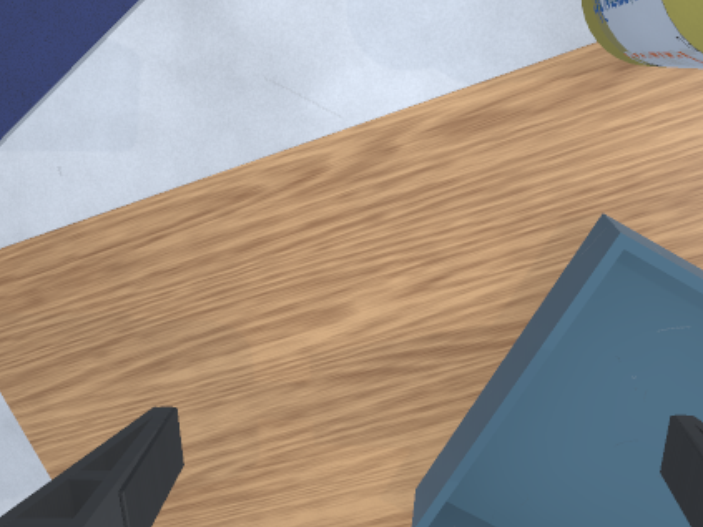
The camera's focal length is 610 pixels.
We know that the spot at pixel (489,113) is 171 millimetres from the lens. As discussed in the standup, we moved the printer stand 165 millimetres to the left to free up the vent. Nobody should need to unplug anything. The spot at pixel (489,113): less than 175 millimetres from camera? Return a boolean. True
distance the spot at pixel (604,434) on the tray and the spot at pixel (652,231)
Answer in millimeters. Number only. 68
